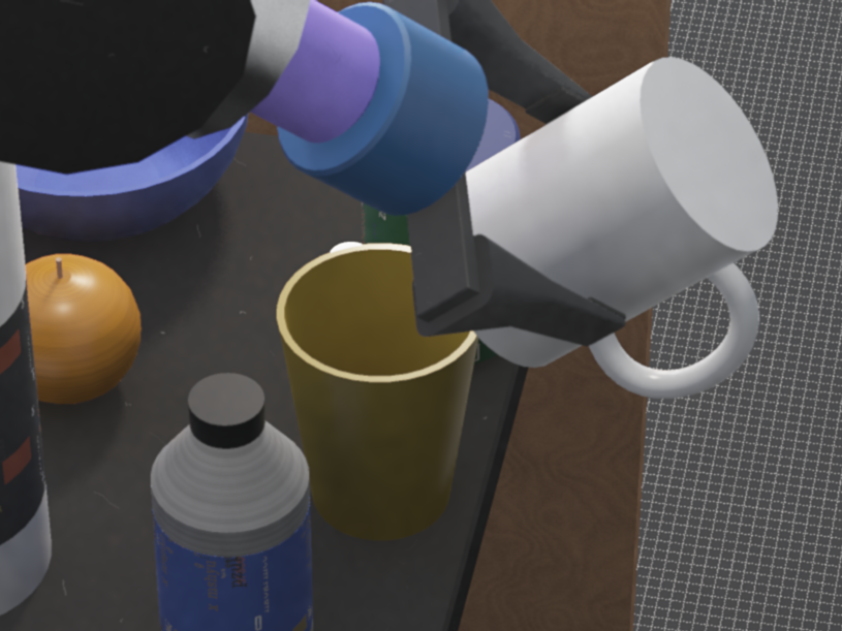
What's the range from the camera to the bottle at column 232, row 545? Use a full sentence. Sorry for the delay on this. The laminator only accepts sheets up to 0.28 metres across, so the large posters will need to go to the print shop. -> The camera sees the bottle at column 232, row 545 at a depth of 1.49 metres.
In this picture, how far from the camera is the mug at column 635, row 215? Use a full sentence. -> Seen from the camera, the mug at column 635, row 215 lies at a depth of 1.24 metres.
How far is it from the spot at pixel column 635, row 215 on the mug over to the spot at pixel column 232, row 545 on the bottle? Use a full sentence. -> The 3D distance between the spot at pixel column 635, row 215 on the mug and the spot at pixel column 232, row 545 on the bottle comes to 0.31 metres.
